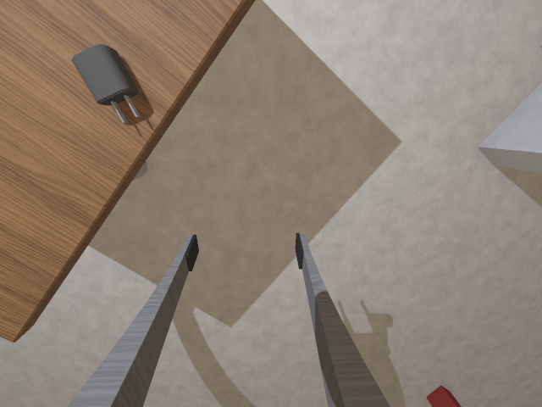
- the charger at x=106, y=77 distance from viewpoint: 197mm
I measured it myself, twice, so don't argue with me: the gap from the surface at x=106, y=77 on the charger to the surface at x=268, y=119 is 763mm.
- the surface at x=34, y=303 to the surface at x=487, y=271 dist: 1643mm
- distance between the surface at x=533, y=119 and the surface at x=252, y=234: 1123mm
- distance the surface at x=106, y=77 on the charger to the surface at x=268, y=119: 763mm
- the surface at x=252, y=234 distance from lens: 1062mm
